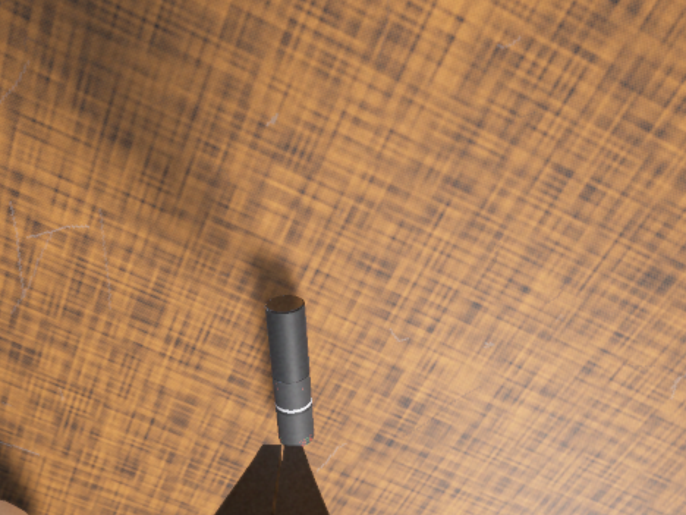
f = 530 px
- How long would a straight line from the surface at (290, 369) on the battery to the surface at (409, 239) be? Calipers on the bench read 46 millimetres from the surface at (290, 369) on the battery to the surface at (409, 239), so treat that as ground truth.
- 46 millimetres.
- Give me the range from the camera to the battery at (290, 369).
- Approx. 141 millimetres.
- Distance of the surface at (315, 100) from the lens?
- Approx. 124 millimetres.
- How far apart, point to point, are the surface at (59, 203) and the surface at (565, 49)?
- Approx. 127 millimetres.
